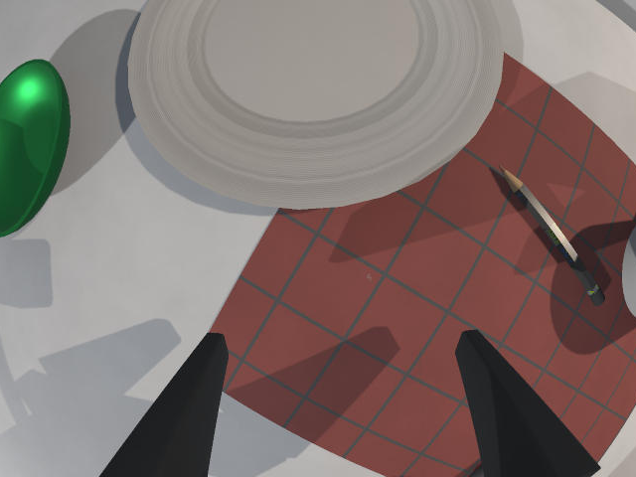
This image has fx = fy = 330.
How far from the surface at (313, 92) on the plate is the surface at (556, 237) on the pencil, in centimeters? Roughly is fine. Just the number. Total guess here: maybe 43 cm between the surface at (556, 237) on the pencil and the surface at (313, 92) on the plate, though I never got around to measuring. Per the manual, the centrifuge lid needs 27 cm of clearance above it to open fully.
15
